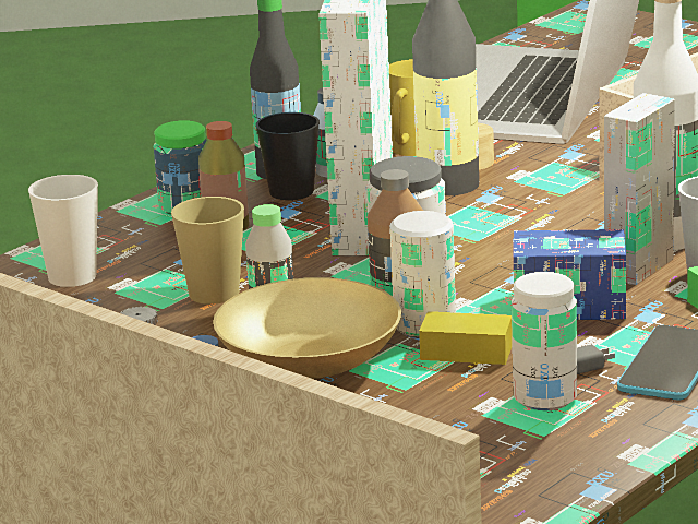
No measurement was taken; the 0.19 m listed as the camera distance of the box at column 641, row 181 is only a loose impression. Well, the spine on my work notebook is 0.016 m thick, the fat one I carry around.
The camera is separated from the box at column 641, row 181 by 2.53 m.
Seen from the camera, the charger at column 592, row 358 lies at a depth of 2.37 m.
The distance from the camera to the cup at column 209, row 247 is 2.54 m.
